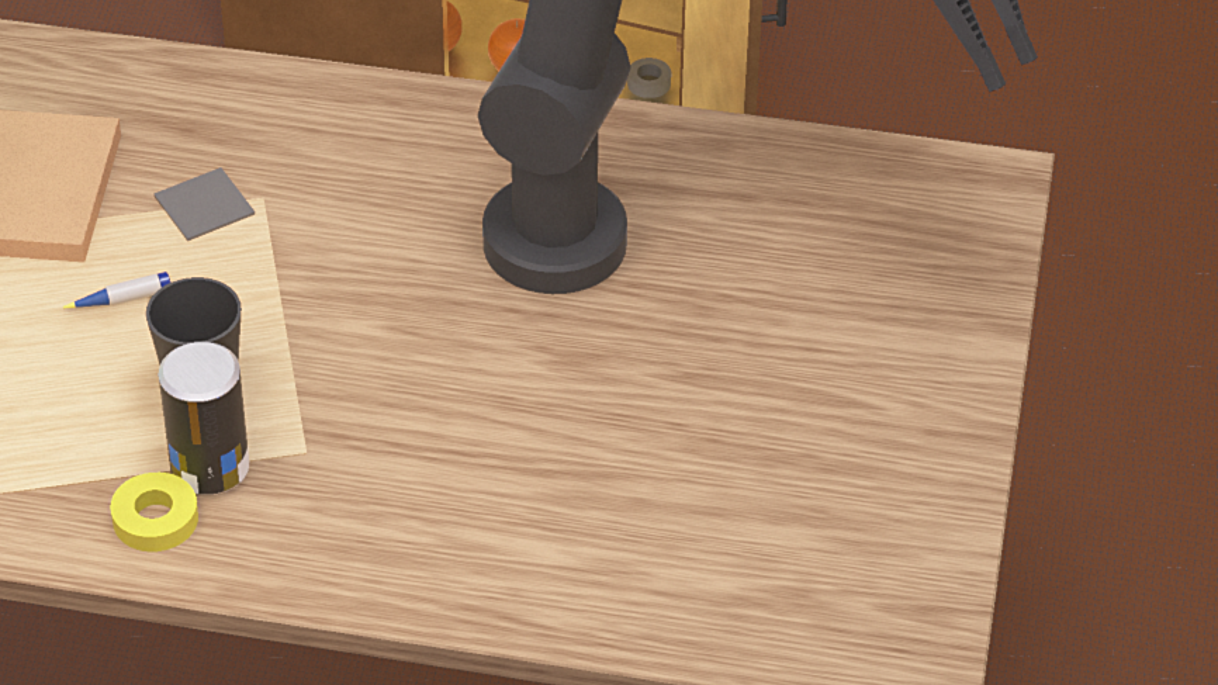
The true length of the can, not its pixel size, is 0.13 m.
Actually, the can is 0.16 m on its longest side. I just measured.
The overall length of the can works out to 0.16 m.
